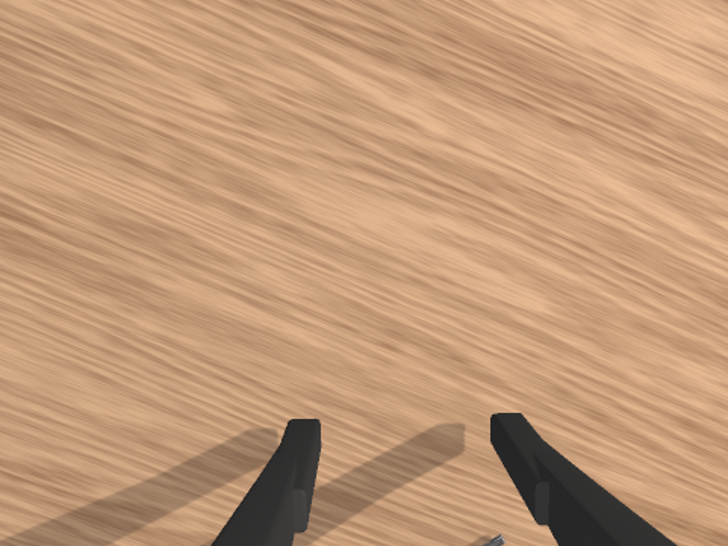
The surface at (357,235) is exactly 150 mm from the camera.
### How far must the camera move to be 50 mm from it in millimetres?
100 mm

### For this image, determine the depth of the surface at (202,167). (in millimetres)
147 mm

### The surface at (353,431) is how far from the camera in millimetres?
156 mm

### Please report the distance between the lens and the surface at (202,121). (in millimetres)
146 mm

